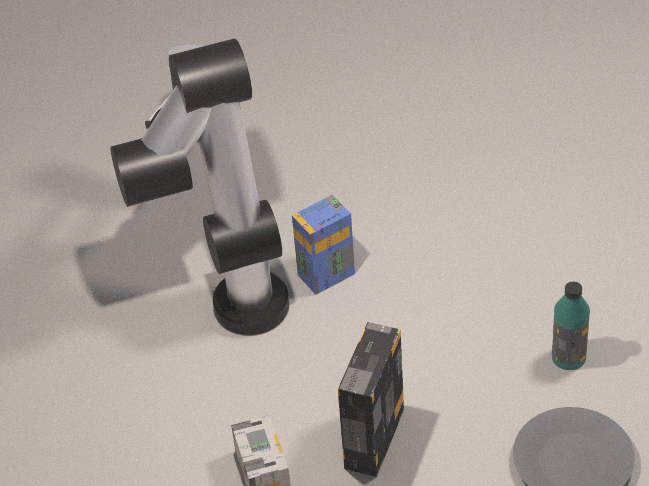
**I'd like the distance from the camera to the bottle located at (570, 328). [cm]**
302

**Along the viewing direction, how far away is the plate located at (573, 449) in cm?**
297

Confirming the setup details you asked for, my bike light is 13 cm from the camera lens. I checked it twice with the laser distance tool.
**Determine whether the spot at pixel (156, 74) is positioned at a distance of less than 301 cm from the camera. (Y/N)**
N

